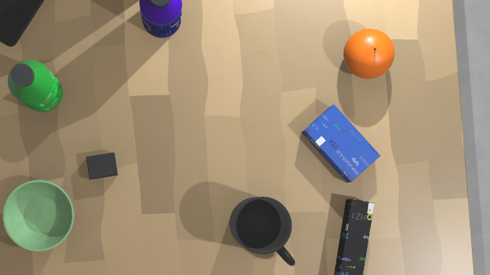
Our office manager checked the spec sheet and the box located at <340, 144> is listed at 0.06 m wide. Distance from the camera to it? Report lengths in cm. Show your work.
Actual size = 6.0 cm (given)
Opposite edges: (325, 158), (356, 130)
Size in pixels = √((356 - 325)² + (158 - 130)²) = 42 px
Focal length ≈ 790 px
Distance = focal length · actual size / size in pixels = 790 · 6.0 / 42 = 112.9 cm
